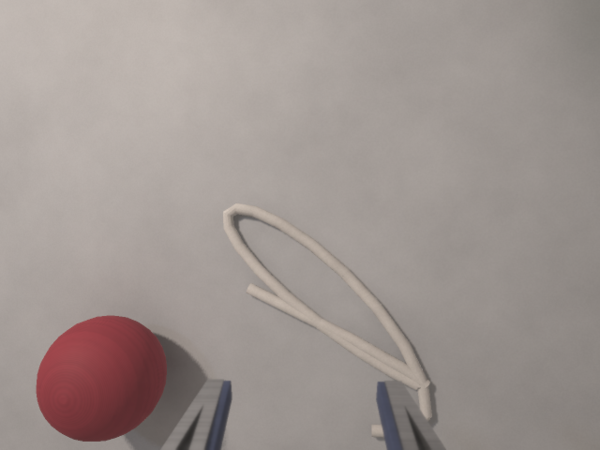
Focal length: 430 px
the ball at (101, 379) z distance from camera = 18.1 cm
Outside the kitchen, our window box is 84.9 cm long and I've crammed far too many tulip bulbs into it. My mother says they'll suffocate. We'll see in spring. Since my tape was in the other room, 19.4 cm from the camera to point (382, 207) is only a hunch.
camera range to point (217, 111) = 22.5 cm
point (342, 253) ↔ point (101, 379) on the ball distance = 12.1 cm
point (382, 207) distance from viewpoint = 21.2 cm
